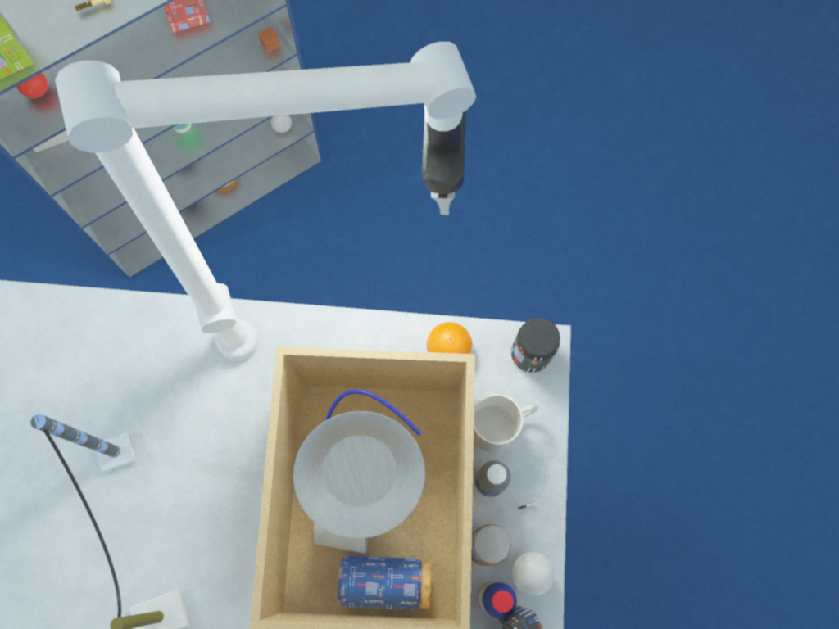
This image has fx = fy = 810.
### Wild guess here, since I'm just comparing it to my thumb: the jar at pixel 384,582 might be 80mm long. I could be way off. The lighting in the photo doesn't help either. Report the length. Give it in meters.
Around 0.14 m

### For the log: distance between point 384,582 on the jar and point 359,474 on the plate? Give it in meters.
Around 0.18 m

